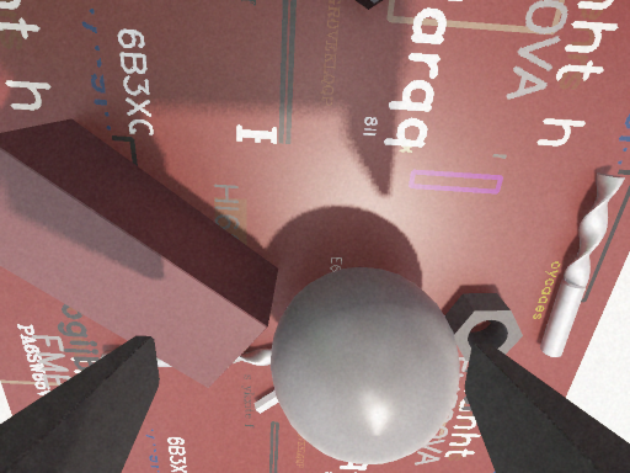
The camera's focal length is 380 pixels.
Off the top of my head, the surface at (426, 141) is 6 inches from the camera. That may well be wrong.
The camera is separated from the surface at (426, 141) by 5.6 inches.
